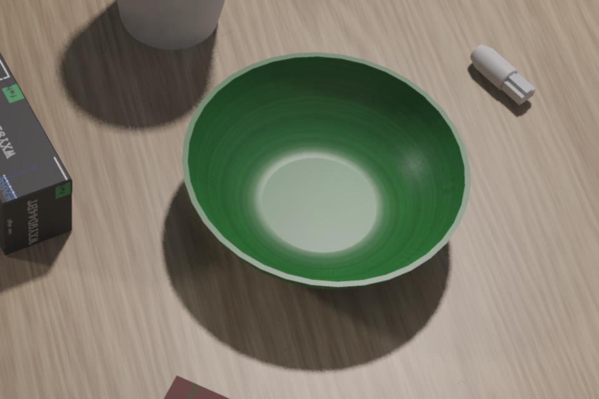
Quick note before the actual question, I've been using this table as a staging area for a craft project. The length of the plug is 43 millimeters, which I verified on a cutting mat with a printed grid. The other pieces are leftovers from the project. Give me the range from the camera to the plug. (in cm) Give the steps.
Actual span = 4.3 cm, as given
Edge pixels: (474, 49), (528, 98)
Span in the image = √((528 − 474)² + (98 − 49)²) = 73 px
Focal length ≈ 1710 px
Depth = focal length × actual span / span in the image = 1710 × 4.3 / 73 = 100.7 cm
